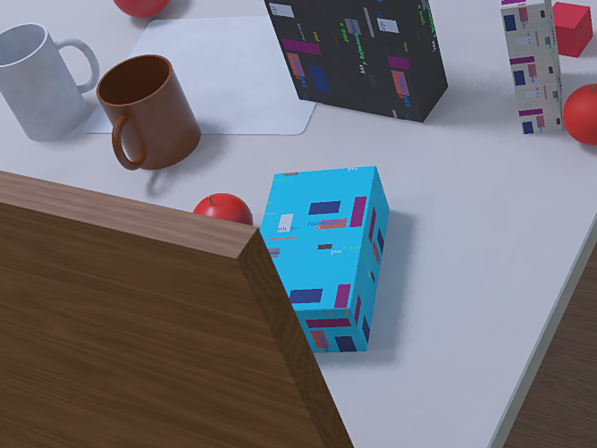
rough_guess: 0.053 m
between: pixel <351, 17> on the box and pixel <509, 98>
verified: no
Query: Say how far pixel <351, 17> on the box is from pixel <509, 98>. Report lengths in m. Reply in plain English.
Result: I'd say 0.192 m.
